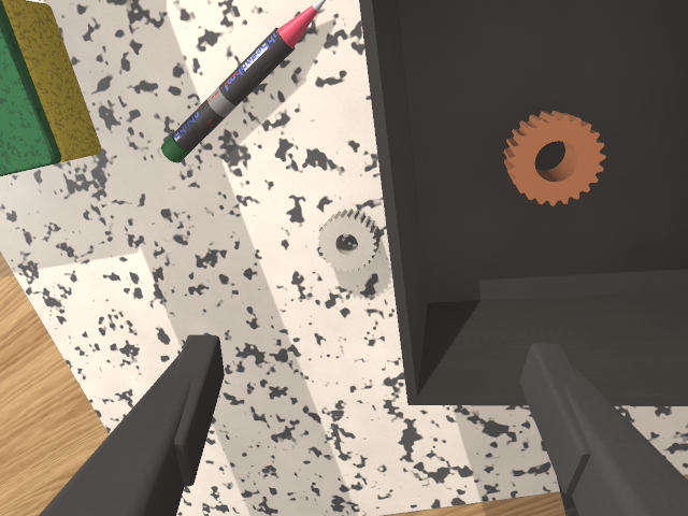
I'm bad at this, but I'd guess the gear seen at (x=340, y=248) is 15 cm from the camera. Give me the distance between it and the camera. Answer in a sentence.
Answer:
The gear seen at (x=340, y=248) is at a depth of 23.5 cm.
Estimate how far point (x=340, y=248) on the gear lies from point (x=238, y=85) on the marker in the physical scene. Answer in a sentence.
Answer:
Between point (x=238, y=85) on the marker and point (x=340, y=248) on the gear, the distance is 8.5 cm.
